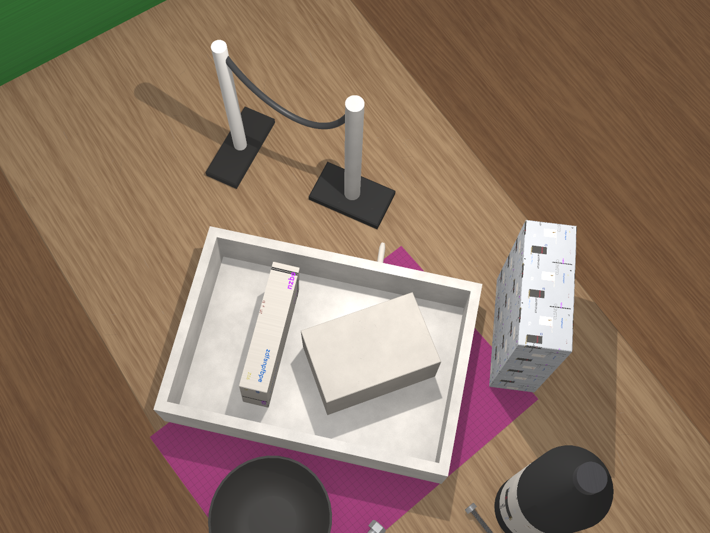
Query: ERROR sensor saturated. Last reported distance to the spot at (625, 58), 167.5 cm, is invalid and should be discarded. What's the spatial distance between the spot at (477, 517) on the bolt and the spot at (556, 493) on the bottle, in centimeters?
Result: Around 25.8 cm
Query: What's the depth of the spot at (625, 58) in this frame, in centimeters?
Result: Around 226.2 cm
